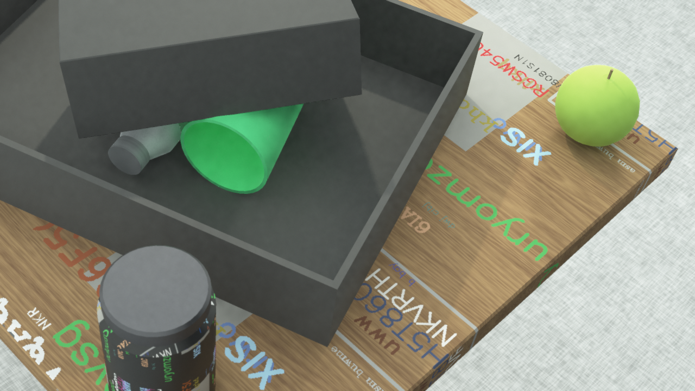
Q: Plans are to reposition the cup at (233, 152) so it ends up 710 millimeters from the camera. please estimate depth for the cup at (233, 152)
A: roughly 846 millimeters
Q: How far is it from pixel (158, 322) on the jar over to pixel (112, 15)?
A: roughly 275 millimeters
